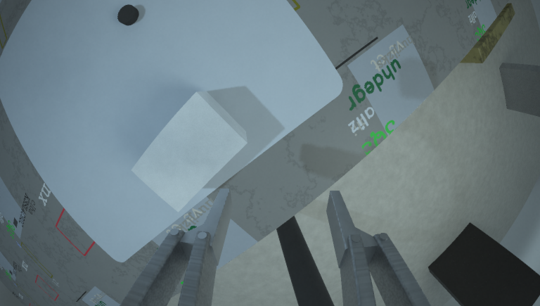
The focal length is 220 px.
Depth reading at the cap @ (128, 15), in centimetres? 16cm
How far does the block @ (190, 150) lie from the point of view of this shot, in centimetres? 17cm
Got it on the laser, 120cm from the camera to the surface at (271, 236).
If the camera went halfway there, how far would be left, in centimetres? 60cm
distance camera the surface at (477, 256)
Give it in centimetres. 126.7cm
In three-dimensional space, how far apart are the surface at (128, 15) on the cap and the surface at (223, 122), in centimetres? 16.2cm
